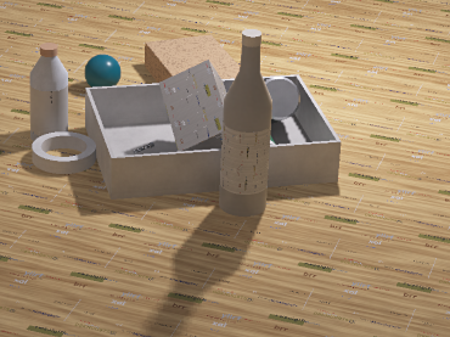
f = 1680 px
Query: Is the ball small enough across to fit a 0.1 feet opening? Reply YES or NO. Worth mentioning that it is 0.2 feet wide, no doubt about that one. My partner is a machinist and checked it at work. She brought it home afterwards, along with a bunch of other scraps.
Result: NO.
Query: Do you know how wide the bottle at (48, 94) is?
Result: 0.2 feet.
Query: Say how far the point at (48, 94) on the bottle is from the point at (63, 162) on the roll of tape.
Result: 0.4 feet.
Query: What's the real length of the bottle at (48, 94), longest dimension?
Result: 0.5 feet.
